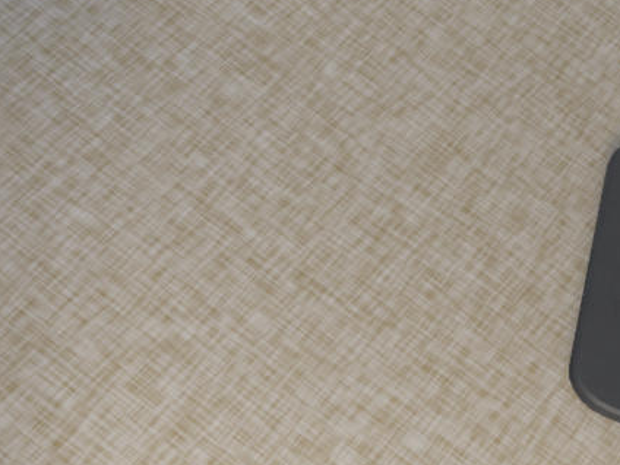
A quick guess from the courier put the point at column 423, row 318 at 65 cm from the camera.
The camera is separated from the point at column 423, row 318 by 128 cm.
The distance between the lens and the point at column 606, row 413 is 127 cm.
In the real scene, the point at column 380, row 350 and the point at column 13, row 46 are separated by 28 cm, point to point.
